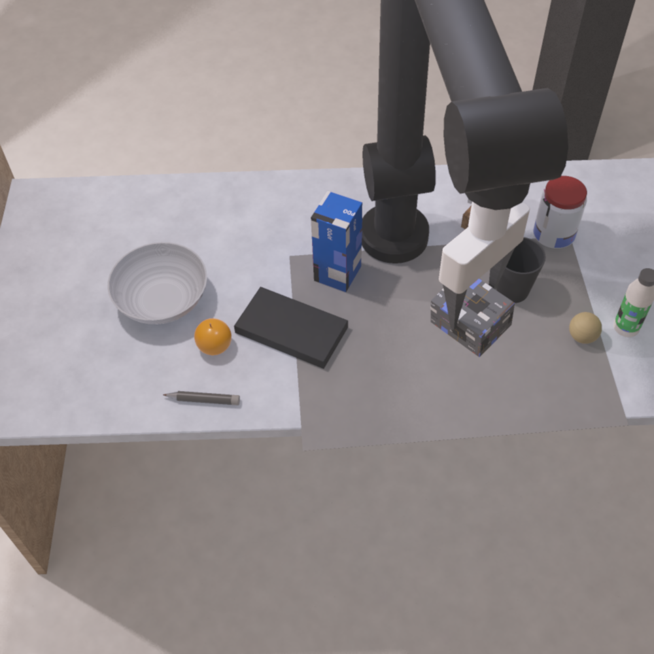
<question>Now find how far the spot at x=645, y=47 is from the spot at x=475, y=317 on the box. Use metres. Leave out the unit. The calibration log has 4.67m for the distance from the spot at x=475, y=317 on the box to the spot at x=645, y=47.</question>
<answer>4.67</answer>
